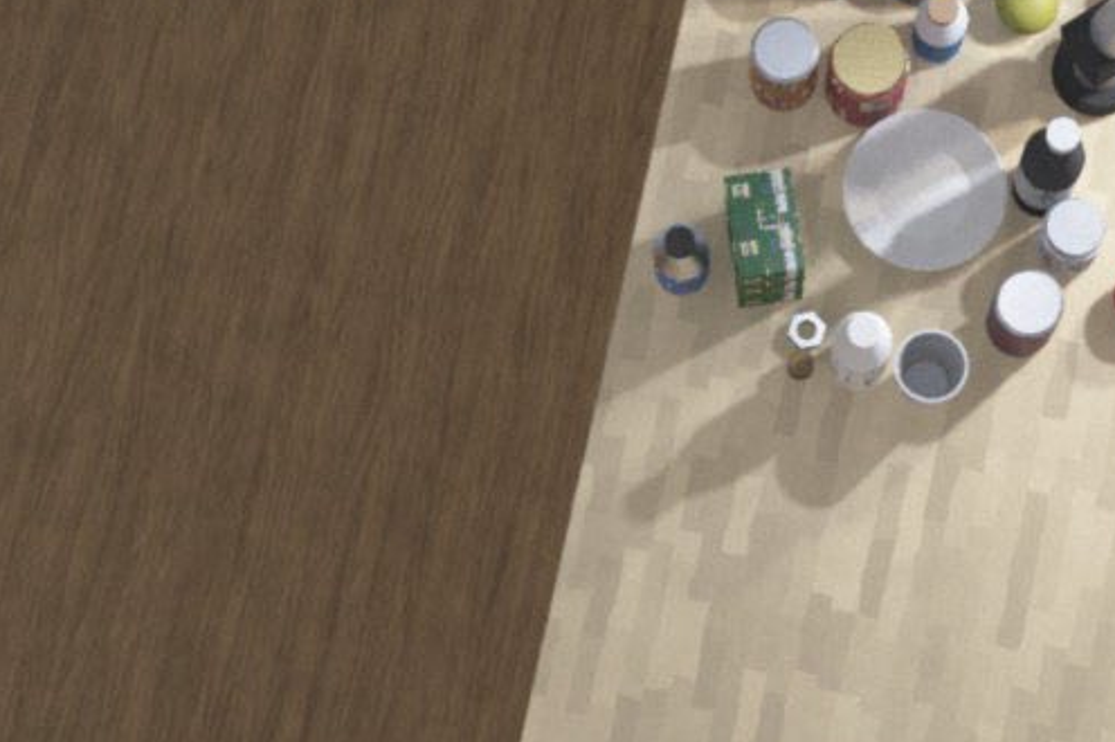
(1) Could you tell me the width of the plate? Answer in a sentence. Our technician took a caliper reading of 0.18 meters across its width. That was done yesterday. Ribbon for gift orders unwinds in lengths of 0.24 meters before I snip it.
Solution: The width of the plate is 0.18 meters.
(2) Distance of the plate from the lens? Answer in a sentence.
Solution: Measured from the camera, the plate is 3.66 meters away.
